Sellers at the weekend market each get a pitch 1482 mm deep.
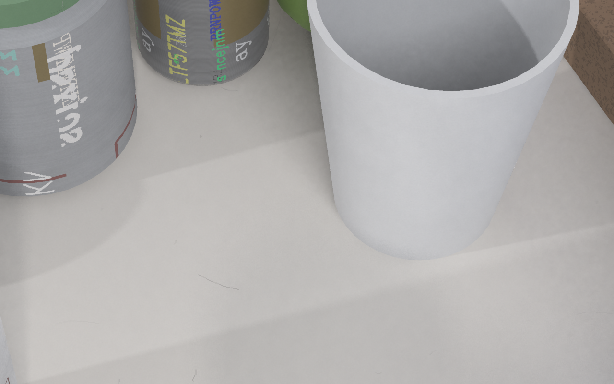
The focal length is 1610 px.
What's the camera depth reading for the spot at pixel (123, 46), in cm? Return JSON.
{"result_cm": 57.4}
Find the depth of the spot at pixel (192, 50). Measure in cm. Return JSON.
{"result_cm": 61.4}
